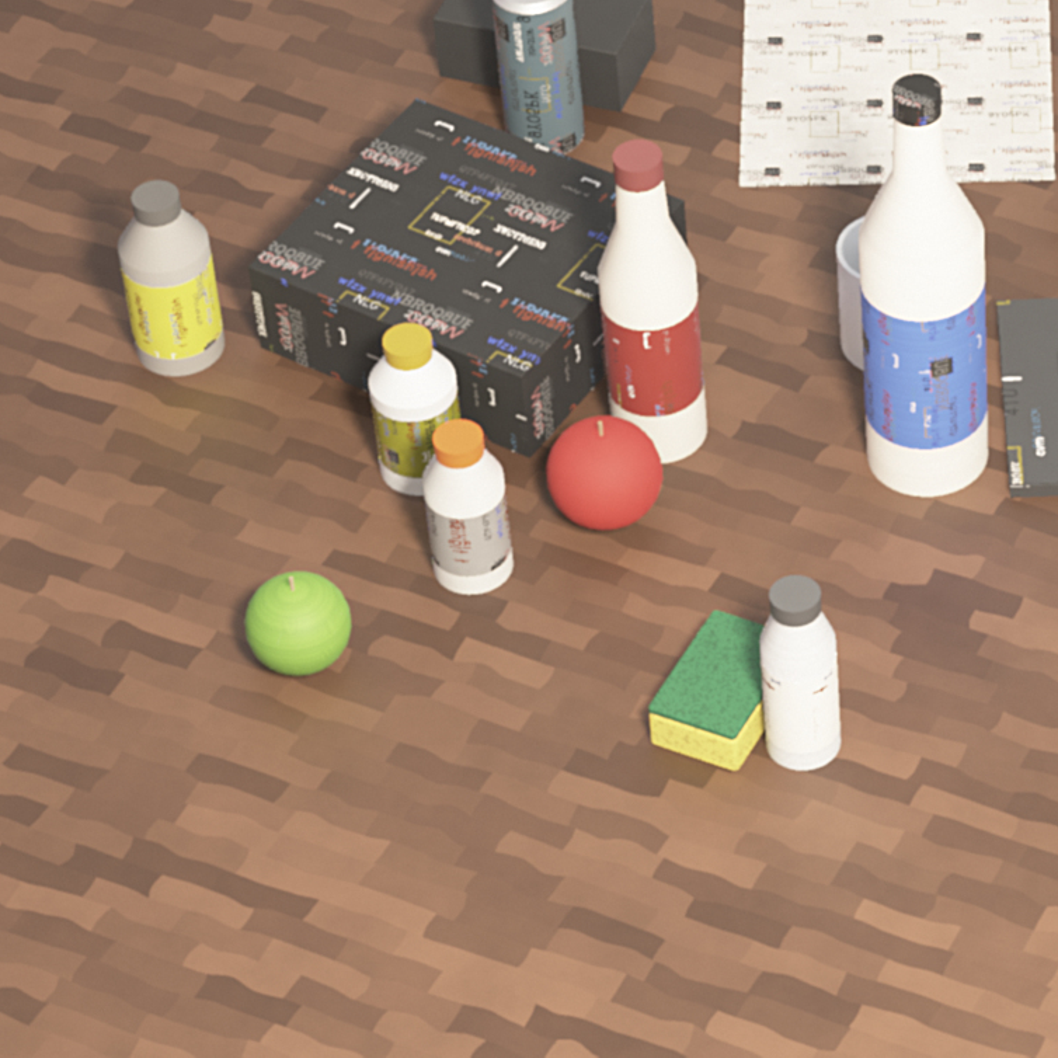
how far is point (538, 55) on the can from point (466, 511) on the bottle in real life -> 40cm
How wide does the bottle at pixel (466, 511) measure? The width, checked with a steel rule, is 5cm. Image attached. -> 5cm
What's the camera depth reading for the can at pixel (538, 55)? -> 354cm
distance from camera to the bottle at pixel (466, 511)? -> 325cm
